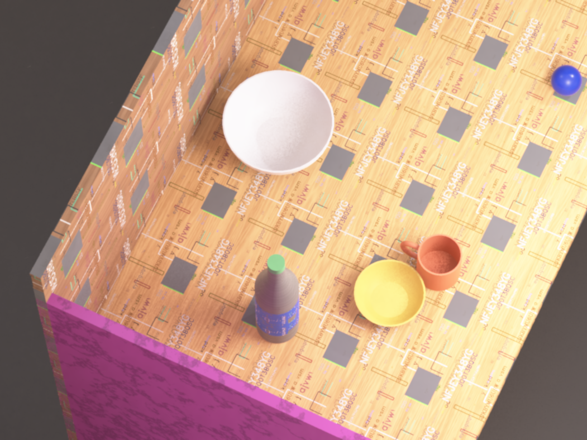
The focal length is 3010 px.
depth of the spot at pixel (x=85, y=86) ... 6.44 m
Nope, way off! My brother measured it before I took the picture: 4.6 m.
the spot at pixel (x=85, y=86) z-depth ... 4.6 m
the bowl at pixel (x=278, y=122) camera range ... 3.89 m
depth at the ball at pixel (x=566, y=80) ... 3.87 m
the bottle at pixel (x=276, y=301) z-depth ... 3.65 m
